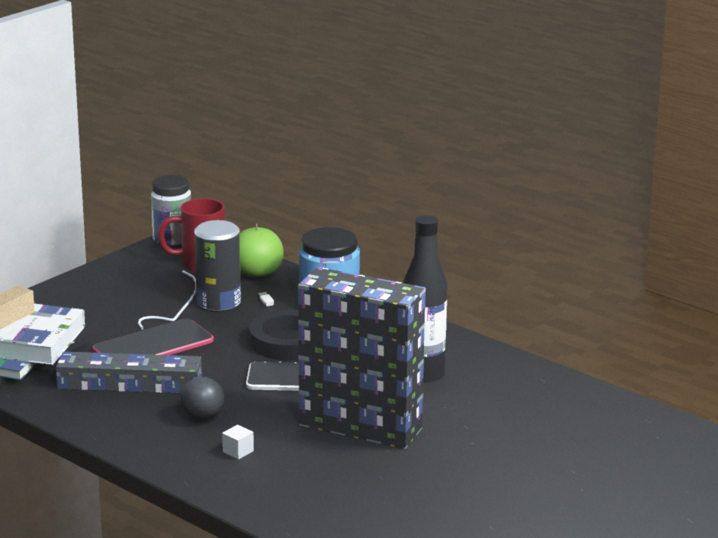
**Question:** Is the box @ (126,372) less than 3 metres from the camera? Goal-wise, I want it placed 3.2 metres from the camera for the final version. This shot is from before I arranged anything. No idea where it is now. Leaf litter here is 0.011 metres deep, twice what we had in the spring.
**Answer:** Yes

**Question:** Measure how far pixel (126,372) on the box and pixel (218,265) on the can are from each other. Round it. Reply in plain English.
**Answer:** My estimate is 0.3 metres.

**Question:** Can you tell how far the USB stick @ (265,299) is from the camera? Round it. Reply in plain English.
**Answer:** Its depth is about 2.9 metres.

